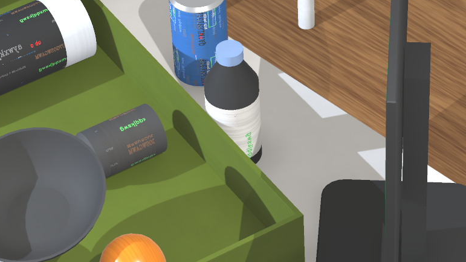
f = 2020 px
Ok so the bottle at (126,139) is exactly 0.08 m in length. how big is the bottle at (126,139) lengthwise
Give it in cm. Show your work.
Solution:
Actual size = 8.0 cm (as stated)
There's nothing to calculate: the length is 8.0 cm.
